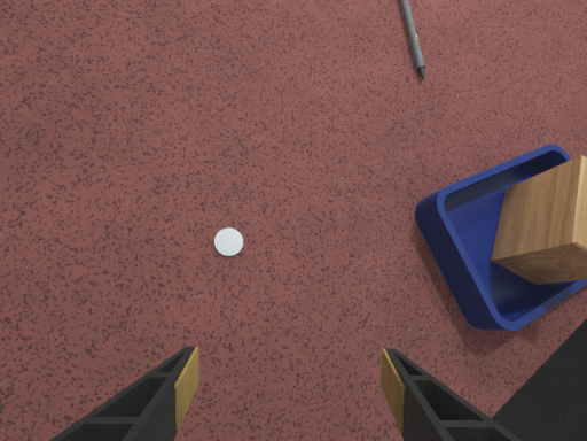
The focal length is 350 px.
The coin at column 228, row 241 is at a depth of 23.6cm.
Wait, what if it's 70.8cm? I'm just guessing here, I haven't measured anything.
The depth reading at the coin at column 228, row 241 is 23.6cm.
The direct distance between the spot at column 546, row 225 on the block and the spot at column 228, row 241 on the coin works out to 22.5cm.
